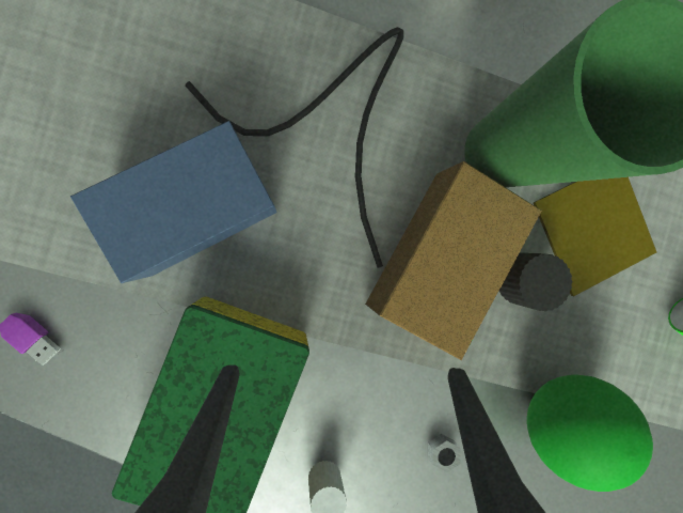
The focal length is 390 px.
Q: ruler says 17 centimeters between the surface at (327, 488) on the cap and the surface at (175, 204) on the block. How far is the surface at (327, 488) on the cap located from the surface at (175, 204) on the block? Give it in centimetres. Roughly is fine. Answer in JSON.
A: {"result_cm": 17}
